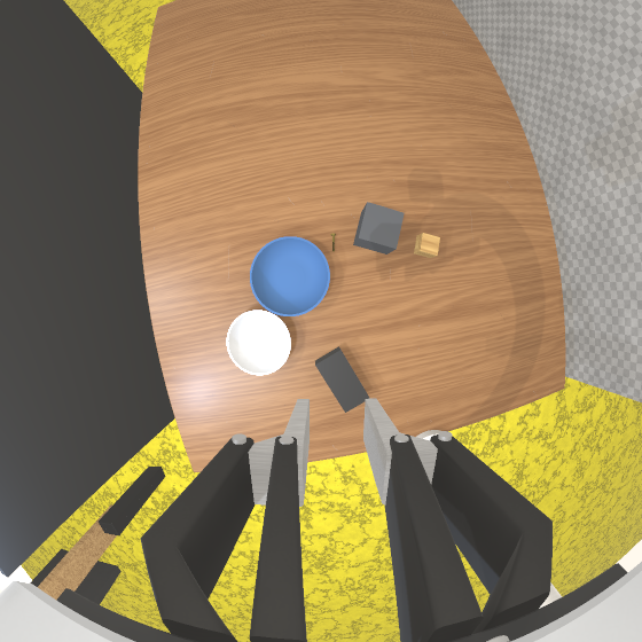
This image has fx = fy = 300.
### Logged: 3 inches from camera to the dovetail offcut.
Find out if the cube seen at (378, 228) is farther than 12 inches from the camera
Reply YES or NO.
YES

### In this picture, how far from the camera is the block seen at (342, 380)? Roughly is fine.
Estimated at 16 inches.

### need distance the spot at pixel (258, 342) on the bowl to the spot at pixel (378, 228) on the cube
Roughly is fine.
It's about 9 inches.

